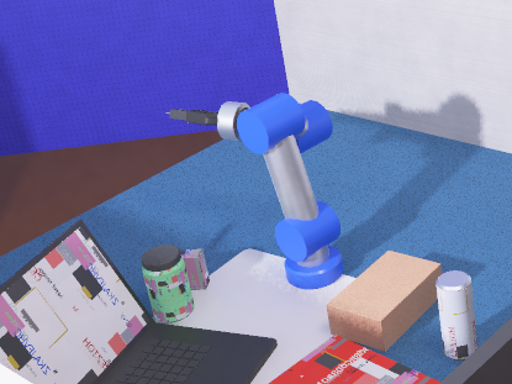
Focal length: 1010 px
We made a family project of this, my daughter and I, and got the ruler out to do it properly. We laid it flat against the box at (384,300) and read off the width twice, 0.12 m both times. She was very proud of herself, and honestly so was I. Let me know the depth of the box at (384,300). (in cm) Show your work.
Real size ≈ 12.0 cm (given)
Endpoints: (361, 274), (411, 324)
Size in pixels = √((411 − 361)² + (324 − 274)²) = 71 px
Distance from the camera = focal length × real size ÷ size in pixels = 1010 × 12.0 ÷ 71 = 170.7 cm
